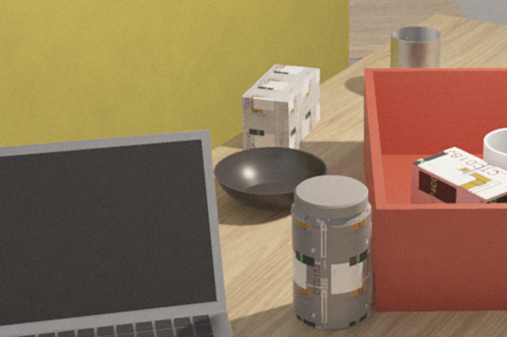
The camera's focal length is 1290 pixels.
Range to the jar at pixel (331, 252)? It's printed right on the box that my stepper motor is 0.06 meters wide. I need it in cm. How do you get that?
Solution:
Real size ≈ 7.7 cm
Edge pixels: (292, 253), (370, 253)
Size in the image = 370 − 292 = 78 px
Distance = focal length × real size / size in the image = 1290 × 7.7 / 78 = 127.3 cm
